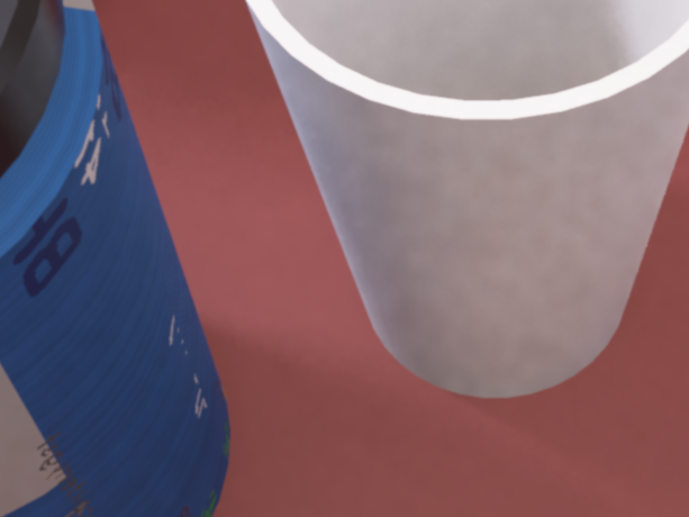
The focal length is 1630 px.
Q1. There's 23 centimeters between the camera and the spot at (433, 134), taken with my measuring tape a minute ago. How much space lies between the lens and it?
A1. Along the camera's viewing axis, the spot at (433, 134) is 23 centimeters out.

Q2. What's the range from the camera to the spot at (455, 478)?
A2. The scene depth at the spot at (455, 478) is 32 centimeters.

